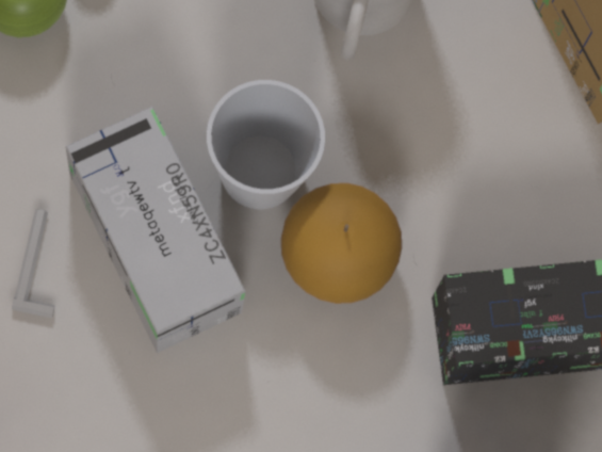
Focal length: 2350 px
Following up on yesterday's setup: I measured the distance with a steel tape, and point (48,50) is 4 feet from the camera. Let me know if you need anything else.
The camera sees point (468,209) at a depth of 4 feet.
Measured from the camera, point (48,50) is 4 feet away.
